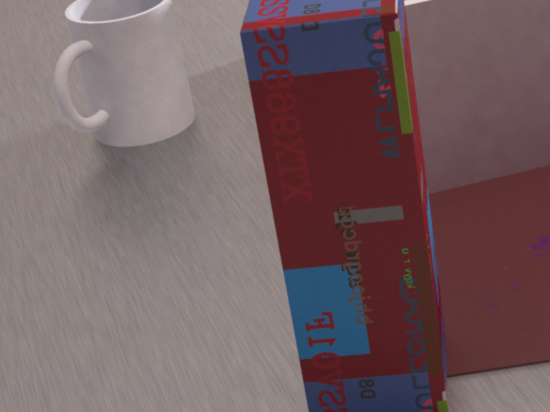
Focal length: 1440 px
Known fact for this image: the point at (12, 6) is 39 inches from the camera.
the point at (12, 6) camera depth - 39 inches
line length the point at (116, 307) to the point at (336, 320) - 6 inches
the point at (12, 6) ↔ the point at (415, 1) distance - 18 inches
